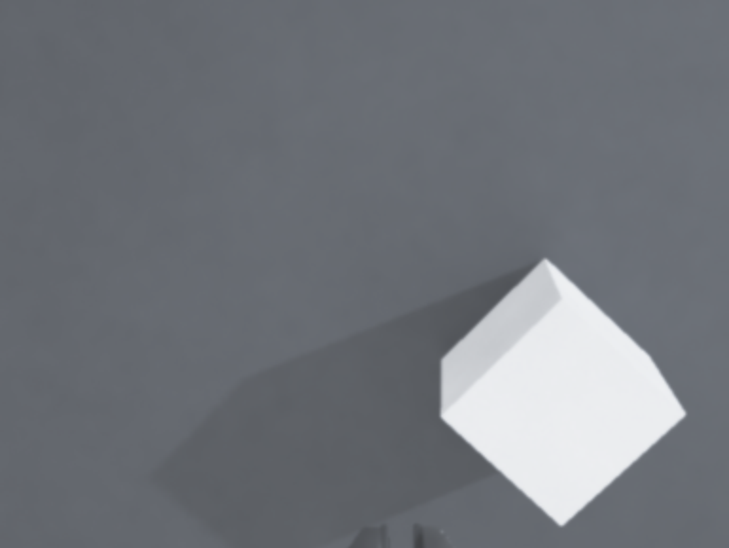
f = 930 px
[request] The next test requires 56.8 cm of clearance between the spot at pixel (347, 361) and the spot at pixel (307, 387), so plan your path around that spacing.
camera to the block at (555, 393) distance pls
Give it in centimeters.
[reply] approximately 19.2 cm
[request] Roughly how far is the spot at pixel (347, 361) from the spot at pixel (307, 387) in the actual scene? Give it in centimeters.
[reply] approximately 1.2 cm
